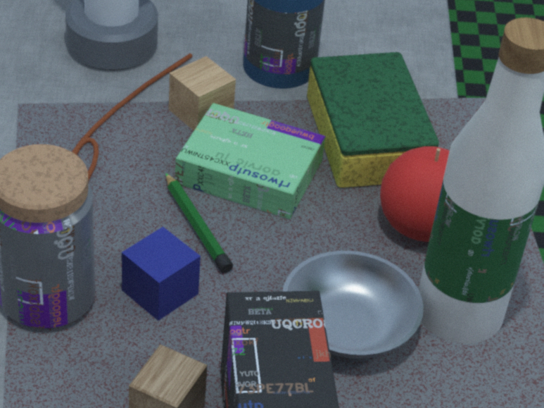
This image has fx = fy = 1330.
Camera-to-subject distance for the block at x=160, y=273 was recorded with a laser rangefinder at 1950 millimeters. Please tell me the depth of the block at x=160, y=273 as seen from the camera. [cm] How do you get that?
Distance from the camera = 195.0 cm (your figure)
There's nothing to calculate: the depth is 195.0 cm.
